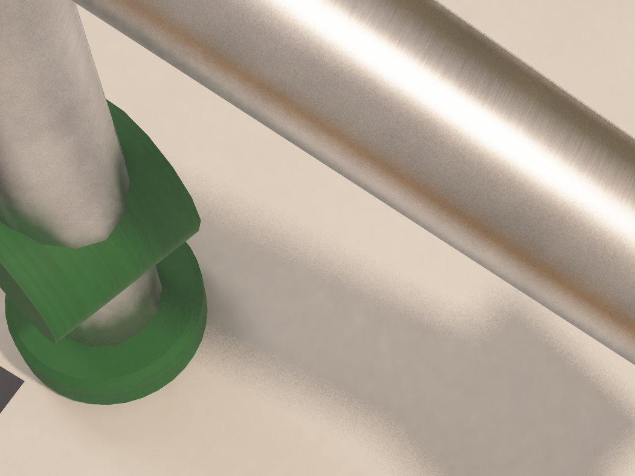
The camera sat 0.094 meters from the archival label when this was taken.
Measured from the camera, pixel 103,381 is 0.748 meters away.
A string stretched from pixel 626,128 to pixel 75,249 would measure 0.381 meters.
